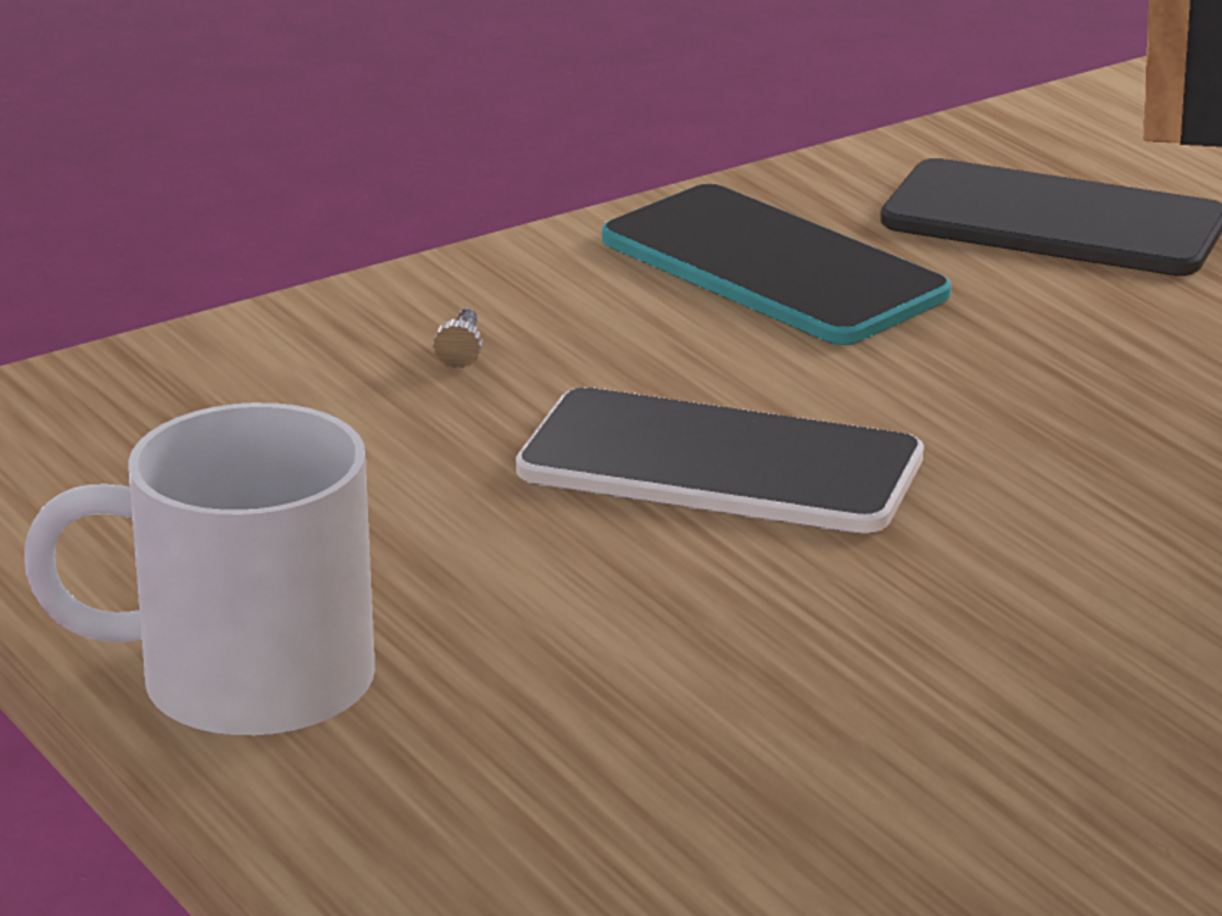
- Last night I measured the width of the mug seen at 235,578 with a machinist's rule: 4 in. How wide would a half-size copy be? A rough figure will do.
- 2 in
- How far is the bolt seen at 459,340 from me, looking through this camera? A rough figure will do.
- around 48 in
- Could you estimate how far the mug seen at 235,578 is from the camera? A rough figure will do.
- around 39 in
